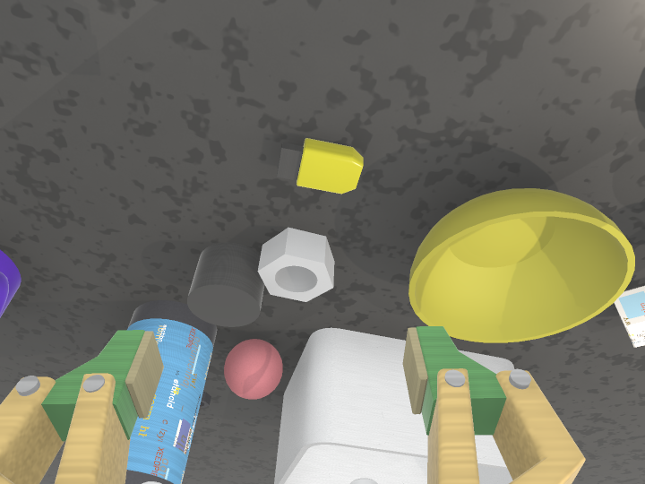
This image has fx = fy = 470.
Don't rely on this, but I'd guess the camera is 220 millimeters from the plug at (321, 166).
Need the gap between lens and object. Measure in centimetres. about 21.7 centimetres
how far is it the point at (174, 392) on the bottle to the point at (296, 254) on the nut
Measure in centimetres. about 12 centimetres
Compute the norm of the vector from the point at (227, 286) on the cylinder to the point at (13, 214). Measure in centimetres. about 13.1 centimetres
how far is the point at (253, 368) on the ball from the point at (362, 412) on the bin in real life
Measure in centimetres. about 8 centimetres
